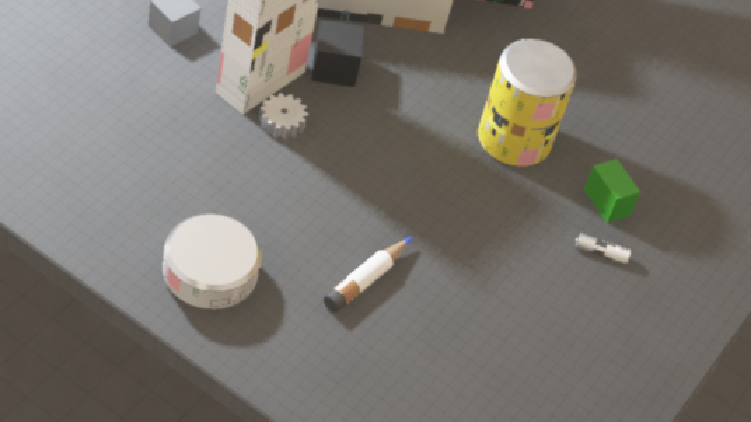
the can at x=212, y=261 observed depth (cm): 151
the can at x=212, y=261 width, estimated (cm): 8
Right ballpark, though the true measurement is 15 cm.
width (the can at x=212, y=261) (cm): 15
